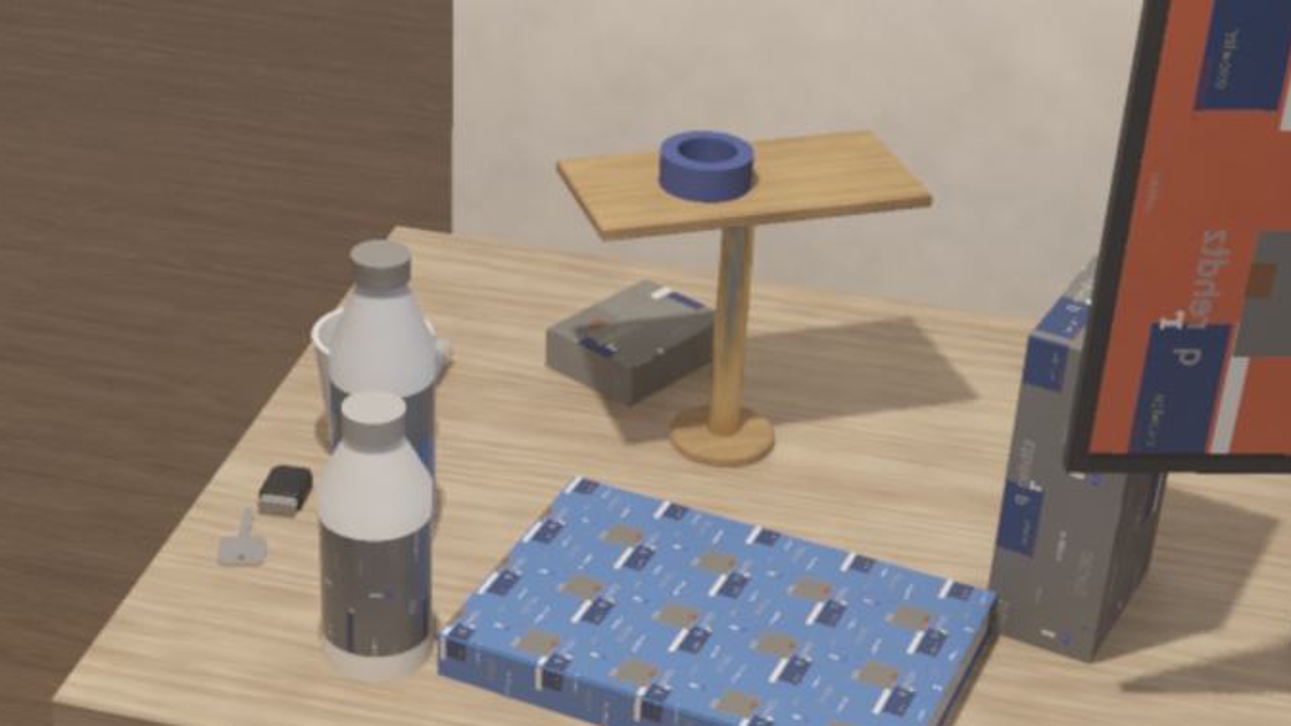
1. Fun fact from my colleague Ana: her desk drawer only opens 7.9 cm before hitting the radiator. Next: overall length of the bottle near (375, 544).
14.7 cm.
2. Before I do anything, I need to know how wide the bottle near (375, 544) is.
5.3 cm.
